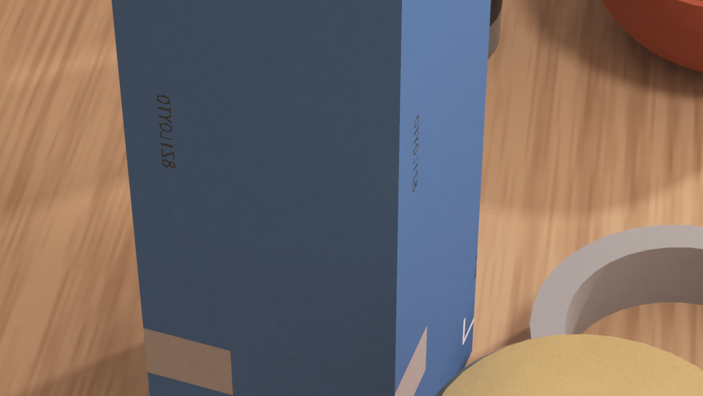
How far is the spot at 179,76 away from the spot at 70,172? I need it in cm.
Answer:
Approximately 21.1 centimeters
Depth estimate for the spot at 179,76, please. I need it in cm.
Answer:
Approximately 50.6 centimeters
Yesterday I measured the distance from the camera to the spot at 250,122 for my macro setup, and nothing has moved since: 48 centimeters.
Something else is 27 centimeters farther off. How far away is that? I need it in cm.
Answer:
75 centimeters
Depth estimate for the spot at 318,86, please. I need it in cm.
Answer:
Approximately 46.6 centimeters
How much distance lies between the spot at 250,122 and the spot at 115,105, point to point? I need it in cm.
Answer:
Approximately 22.3 centimeters
